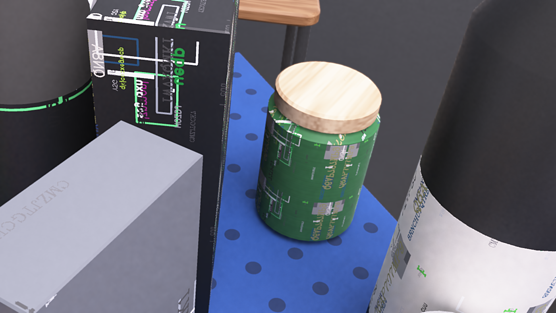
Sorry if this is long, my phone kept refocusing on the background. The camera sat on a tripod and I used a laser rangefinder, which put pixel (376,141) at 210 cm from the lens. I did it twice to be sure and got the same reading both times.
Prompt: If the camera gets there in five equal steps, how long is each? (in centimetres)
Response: That comes to 42 cm.

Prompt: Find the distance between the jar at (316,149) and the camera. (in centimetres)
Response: It's 48.6 cm away.

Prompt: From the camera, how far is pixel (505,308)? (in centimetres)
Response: The camera is 34.1 cm from pixel (505,308).

